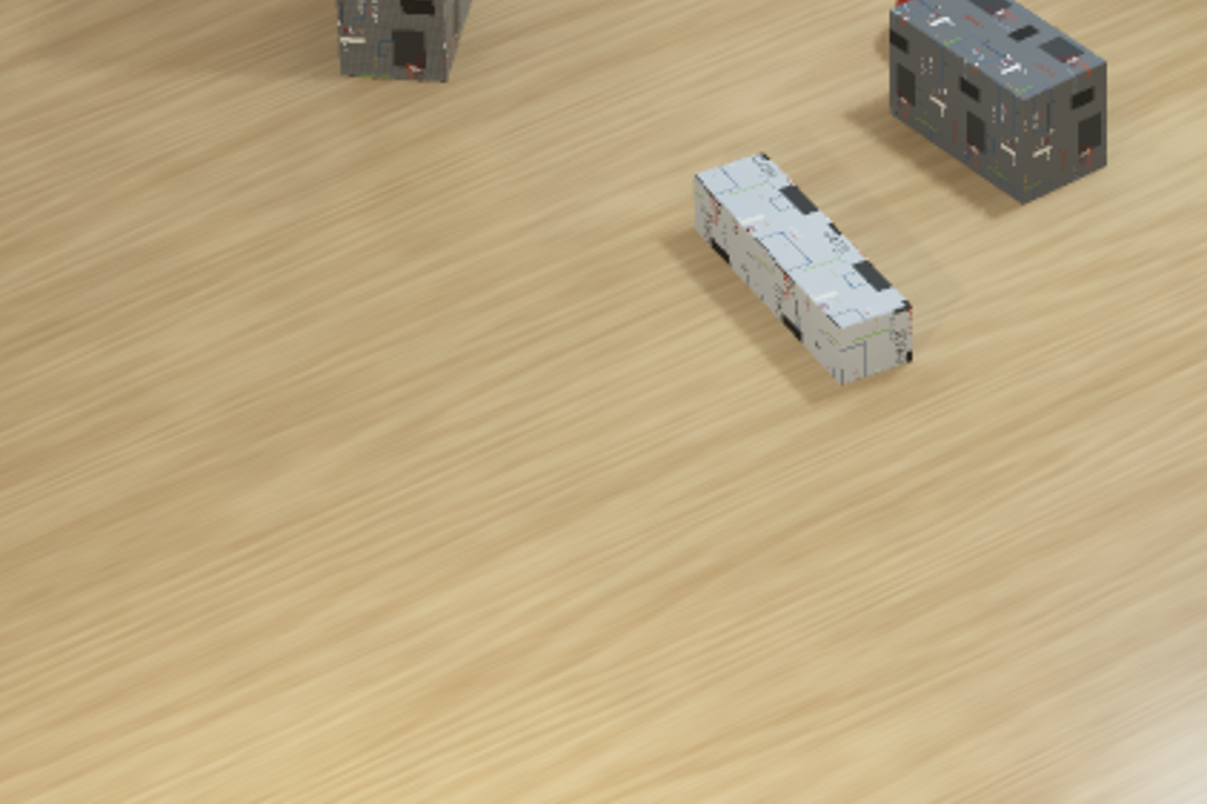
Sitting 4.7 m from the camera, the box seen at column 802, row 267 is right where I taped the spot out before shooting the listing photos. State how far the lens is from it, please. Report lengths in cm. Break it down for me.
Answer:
Distance ≈ 470.0 cm (as stated)
There's nothing to calculate: the depth is 470.0 cm.
